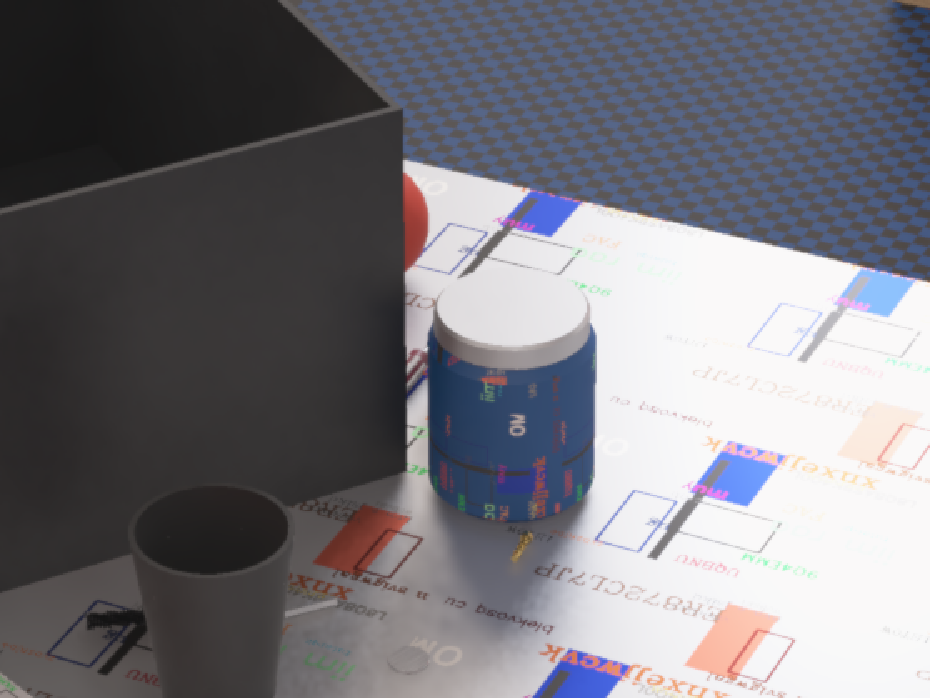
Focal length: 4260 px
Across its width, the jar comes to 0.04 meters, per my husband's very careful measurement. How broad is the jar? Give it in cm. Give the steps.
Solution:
True span: about 4.0 cm (your figure)
There's nothing to calculate: the width is 4.0 cm.
